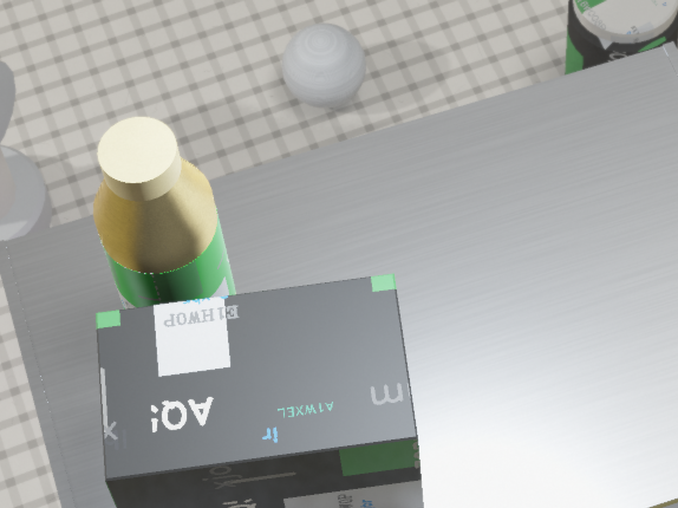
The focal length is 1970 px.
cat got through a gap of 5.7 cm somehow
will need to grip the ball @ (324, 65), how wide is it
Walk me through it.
Distance from the camera ≈ 153.5 cm
Edge pixels: (294, 36), (354, 95)
Span in the image = √((354 - 294)² + (95 - 36)²) = 84 px
Physical span = distance from the camera · span in the image / focal length = 153.5 · 84 / 1970 = 6.5 cm
